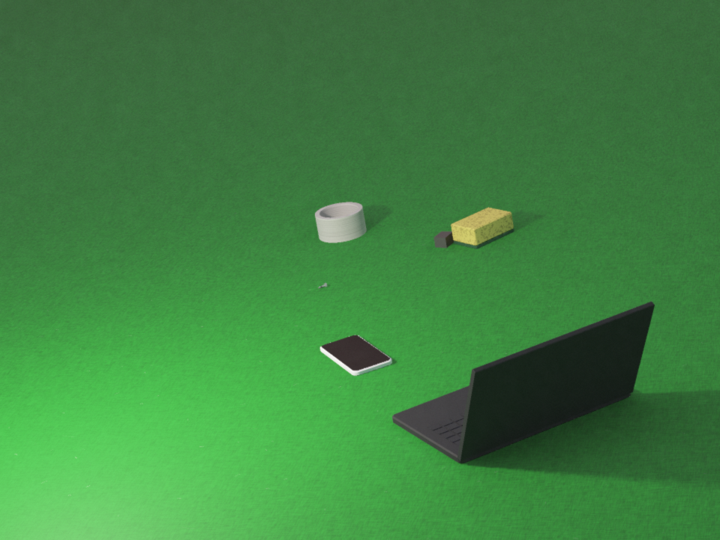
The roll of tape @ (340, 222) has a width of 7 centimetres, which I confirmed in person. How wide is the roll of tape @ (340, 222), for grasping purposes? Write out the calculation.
Actual span ≈ 7.0 cm (given)
No estimate is needed, so the answer is 7.0 cm.
